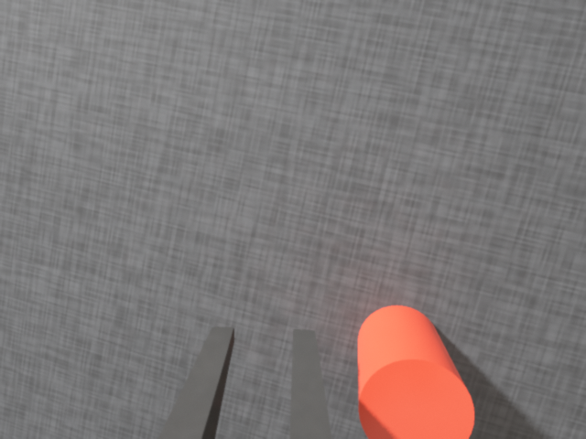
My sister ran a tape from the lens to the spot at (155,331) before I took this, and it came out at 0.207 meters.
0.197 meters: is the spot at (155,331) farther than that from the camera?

yep

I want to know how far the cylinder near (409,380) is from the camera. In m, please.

The depth is 0.131 meters.

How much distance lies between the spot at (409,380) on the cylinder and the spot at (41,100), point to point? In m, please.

Straight line: 0.22 meters.

